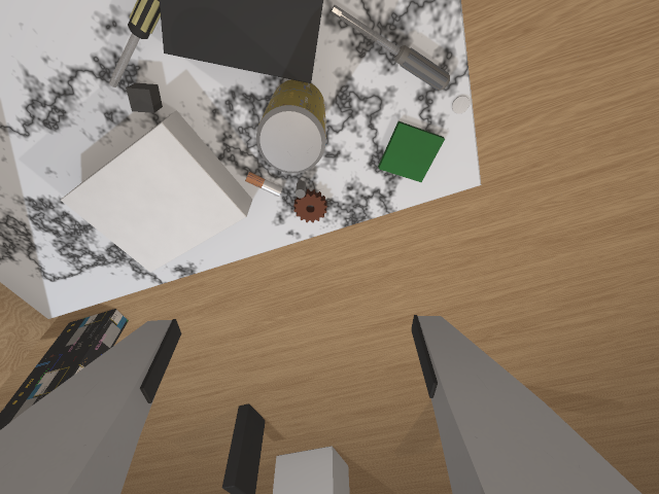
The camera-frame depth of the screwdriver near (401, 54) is 0.37 meters.
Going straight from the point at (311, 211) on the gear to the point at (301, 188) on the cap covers 0.05 meters.
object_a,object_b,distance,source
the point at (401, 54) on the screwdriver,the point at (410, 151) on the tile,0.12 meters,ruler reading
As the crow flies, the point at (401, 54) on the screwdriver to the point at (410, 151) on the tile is 0.12 meters.
